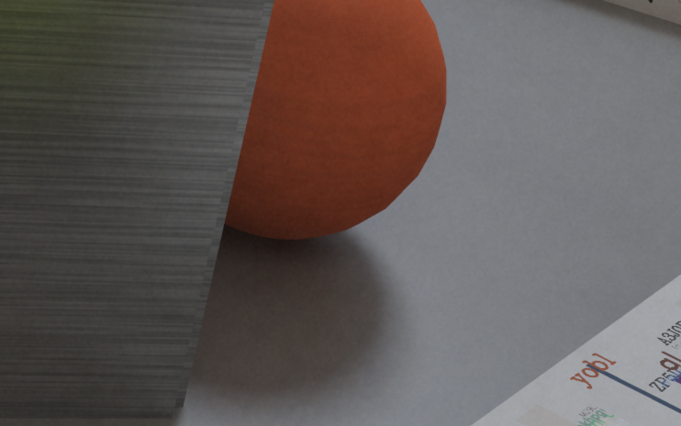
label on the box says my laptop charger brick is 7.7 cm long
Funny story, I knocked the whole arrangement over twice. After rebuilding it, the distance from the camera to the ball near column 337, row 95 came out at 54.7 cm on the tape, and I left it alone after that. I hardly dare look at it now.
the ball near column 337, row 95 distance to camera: 54.7 cm
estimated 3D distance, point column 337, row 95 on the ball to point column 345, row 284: 4.2 cm
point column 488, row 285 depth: 58.3 cm
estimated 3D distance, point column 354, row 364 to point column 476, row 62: 13.7 cm
